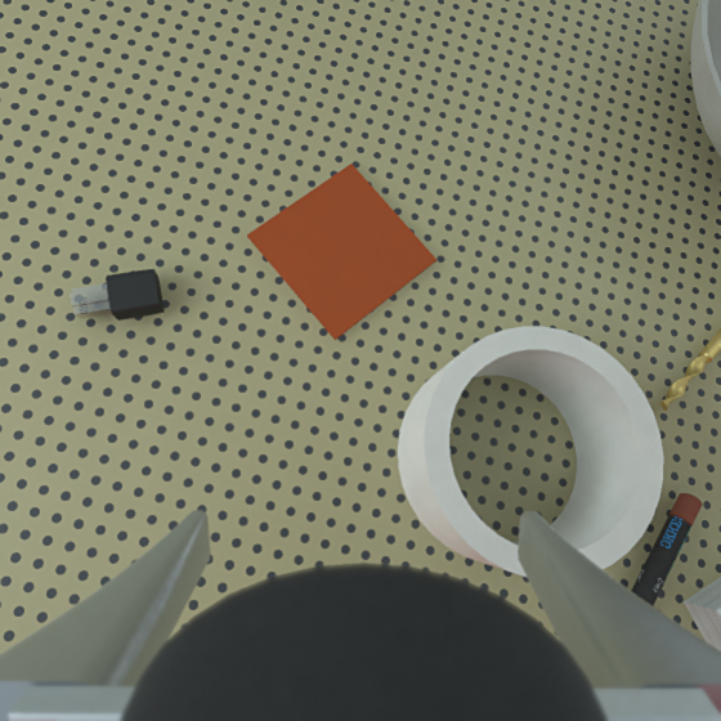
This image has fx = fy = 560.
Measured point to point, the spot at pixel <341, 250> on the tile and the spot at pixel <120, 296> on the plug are 4 inches apart.
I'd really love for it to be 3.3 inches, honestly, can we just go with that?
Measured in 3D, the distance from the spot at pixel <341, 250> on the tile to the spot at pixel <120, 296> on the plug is 4 inches.
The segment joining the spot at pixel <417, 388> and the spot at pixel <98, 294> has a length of 5.7 inches.
